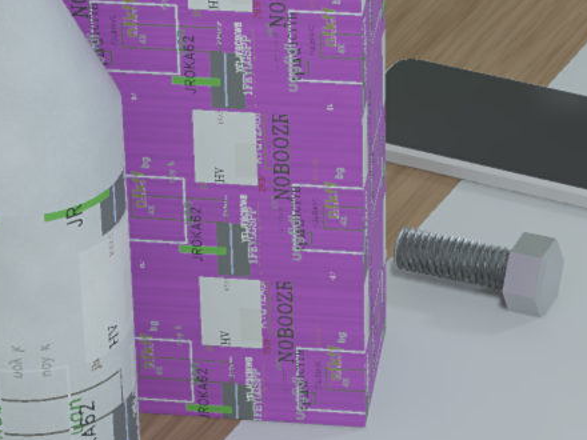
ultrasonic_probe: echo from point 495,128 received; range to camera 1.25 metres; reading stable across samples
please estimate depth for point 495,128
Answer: 1.25 metres
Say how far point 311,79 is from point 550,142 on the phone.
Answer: 0.23 metres
